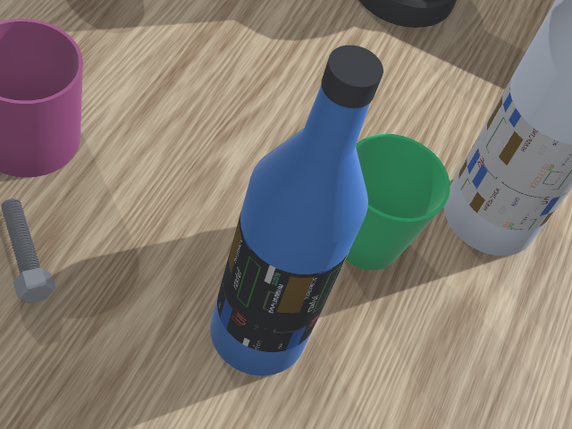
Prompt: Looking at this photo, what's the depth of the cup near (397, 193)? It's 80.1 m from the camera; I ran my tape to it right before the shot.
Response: About 80.1 cm, going by the photo. Is 80.1 m a typo?

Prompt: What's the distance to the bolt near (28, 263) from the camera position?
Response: 71.6 cm

